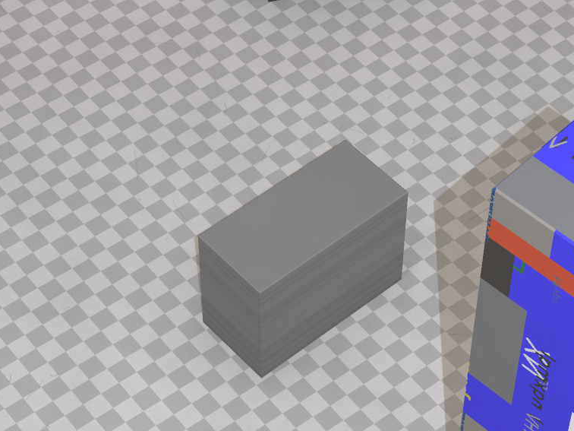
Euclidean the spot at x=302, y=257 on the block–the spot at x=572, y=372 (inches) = 6.6
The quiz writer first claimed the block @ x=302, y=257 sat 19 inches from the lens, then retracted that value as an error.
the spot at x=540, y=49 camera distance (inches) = 37.3
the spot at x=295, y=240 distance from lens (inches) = 30.9
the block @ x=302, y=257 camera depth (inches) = 30.7
